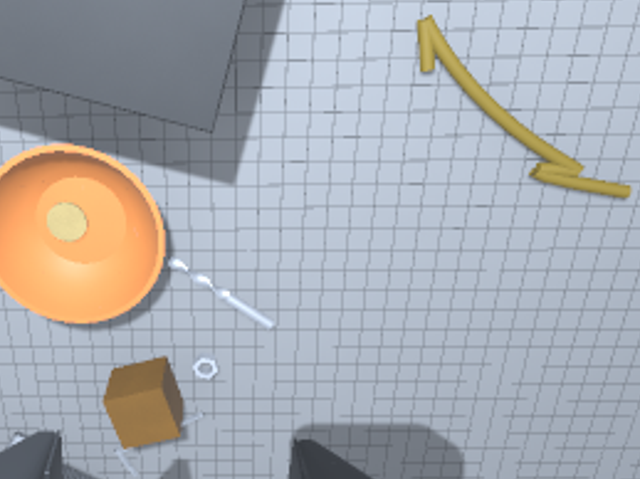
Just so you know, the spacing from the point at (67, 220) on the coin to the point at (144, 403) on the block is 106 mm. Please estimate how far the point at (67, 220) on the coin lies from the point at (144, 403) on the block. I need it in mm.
106
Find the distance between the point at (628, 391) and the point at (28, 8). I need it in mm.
377
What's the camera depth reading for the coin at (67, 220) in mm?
334
